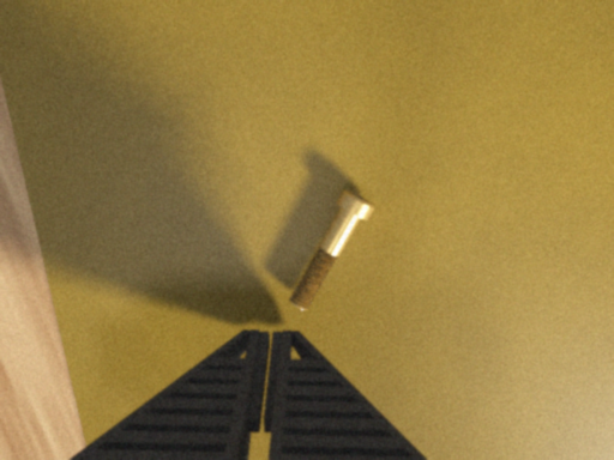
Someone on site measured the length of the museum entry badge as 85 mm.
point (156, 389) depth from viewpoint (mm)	125
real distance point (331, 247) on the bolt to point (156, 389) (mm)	56
